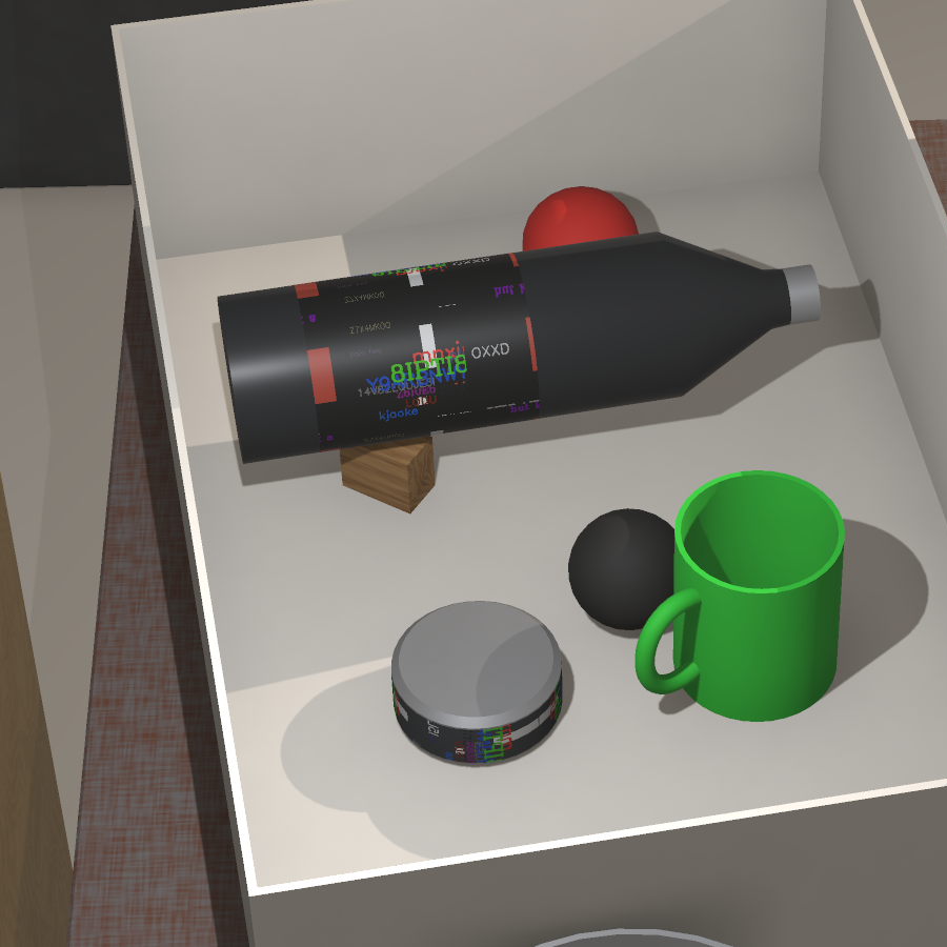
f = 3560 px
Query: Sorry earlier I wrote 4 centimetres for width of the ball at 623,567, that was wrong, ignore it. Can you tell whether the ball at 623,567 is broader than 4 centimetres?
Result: Yes.
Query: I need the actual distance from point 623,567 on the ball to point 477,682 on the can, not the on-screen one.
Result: Approx. 10 centimetres.
